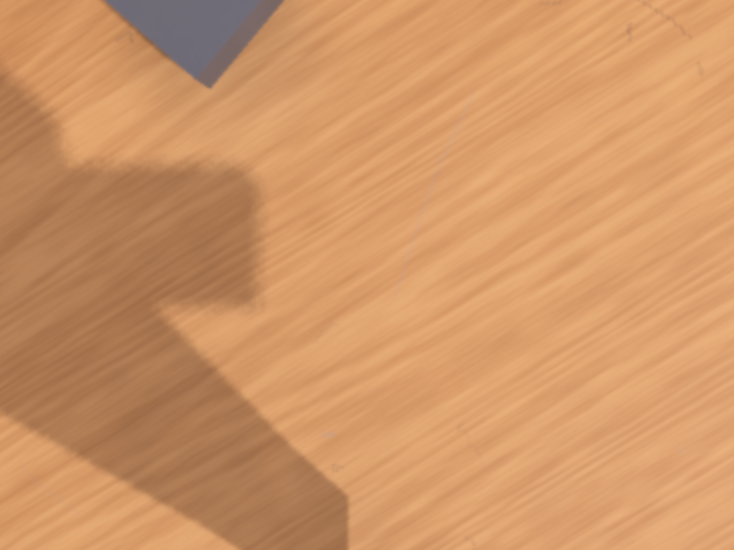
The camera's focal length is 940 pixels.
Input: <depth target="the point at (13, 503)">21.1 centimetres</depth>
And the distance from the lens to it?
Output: 21.1 centimetres
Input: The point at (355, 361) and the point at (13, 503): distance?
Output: 8.3 centimetres
